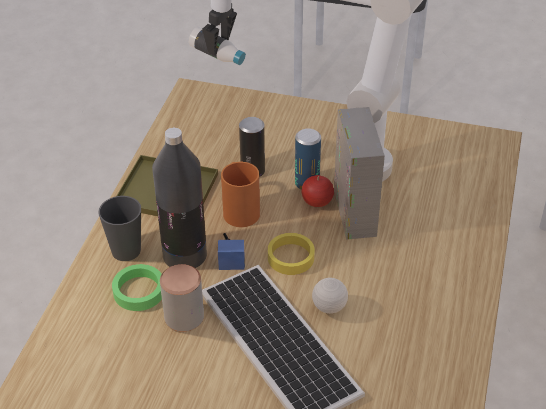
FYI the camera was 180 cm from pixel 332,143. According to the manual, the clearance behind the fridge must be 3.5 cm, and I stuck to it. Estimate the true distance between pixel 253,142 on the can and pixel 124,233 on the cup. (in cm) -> 28 cm
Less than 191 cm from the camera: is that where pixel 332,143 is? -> yes
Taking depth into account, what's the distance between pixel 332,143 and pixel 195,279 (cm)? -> 48 cm
